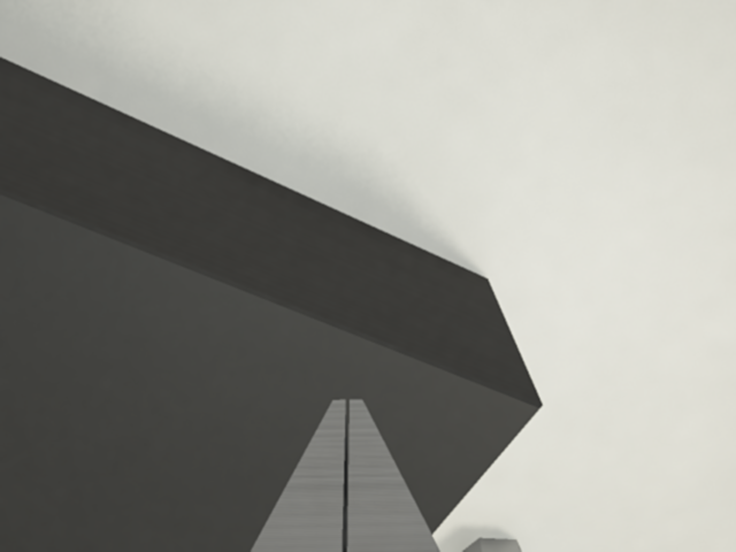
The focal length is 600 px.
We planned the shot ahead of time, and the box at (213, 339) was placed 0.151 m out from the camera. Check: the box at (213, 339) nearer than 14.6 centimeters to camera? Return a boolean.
False
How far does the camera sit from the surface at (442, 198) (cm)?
21.3 centimeters
